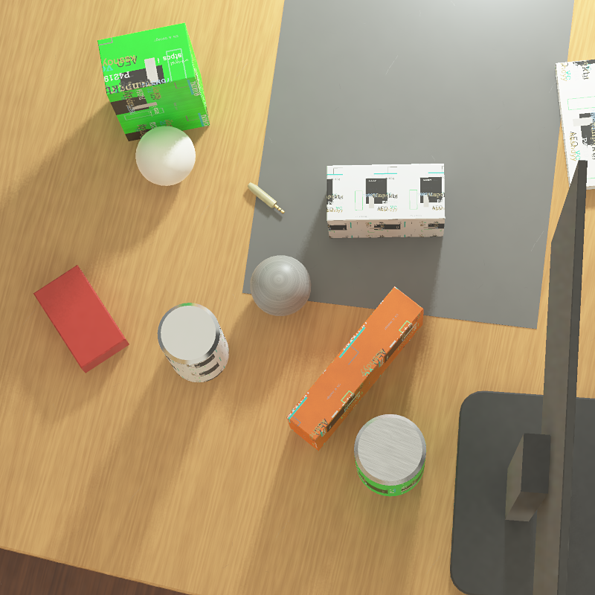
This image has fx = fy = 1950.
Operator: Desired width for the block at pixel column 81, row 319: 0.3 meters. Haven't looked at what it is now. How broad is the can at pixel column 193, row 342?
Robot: 0.06 meters
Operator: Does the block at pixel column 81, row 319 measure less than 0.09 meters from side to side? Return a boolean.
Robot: True
